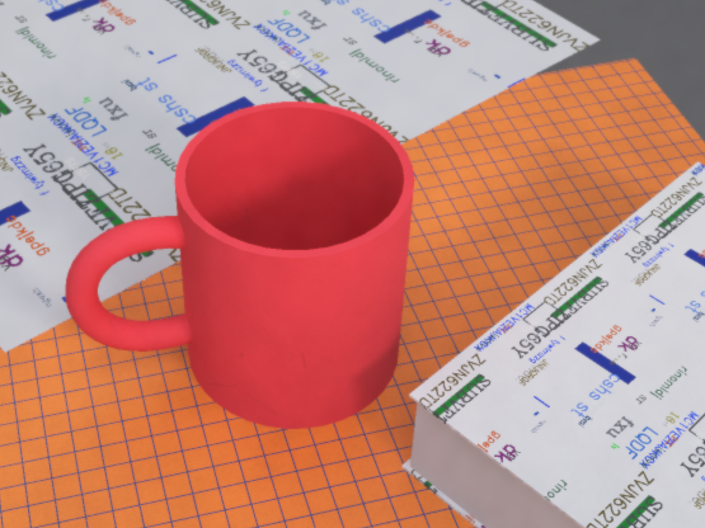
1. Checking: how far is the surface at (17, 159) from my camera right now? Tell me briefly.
Around 48.4 centimetres.
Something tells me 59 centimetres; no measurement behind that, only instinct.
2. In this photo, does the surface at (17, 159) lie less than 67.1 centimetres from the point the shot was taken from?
Yes.
